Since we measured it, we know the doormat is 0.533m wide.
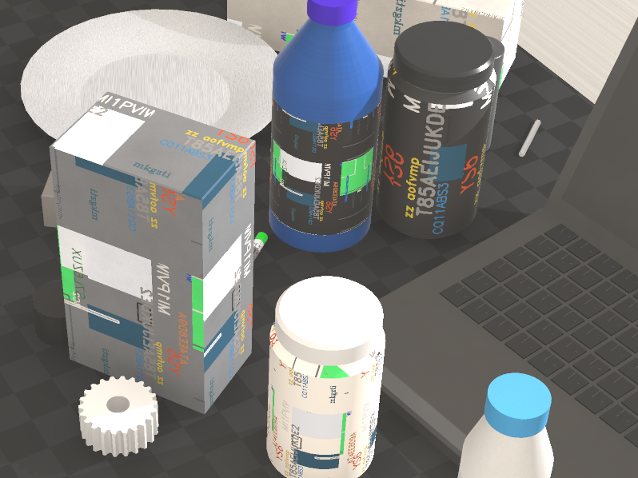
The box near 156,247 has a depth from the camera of 0.808m.
